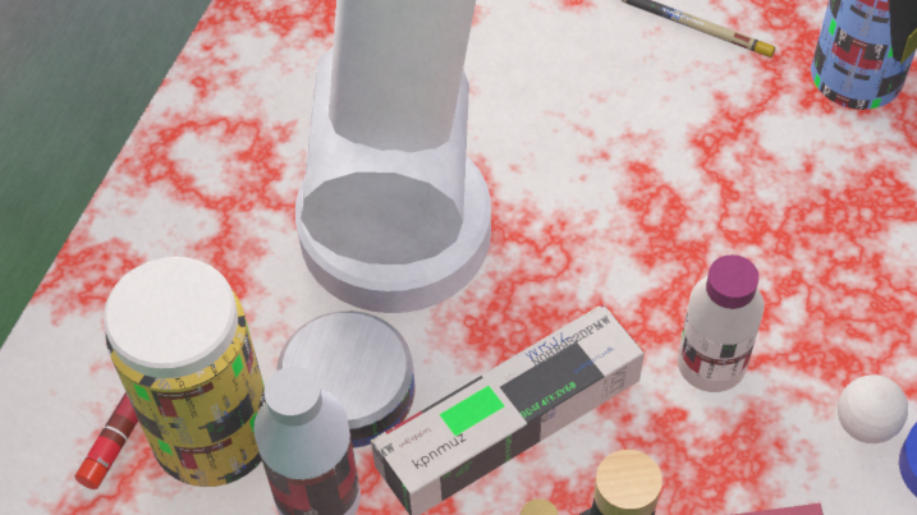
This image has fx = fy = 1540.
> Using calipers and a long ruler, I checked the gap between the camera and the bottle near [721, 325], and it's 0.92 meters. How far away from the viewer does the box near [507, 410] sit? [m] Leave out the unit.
0.938
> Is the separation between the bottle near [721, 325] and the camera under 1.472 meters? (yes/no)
Yes.
